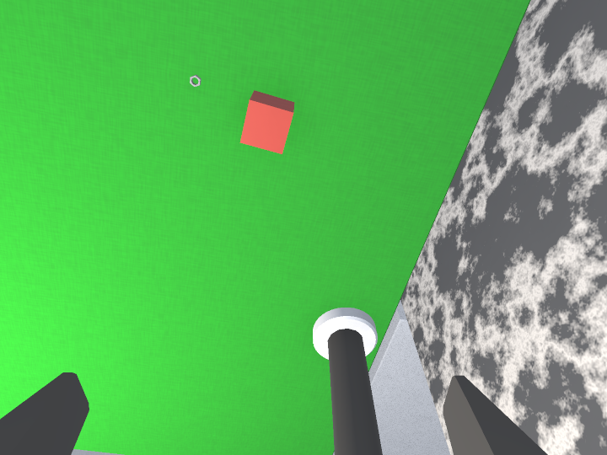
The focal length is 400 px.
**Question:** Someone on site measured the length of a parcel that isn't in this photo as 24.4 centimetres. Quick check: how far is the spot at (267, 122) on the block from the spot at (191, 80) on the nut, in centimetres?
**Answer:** Around 9.1 centimetres.

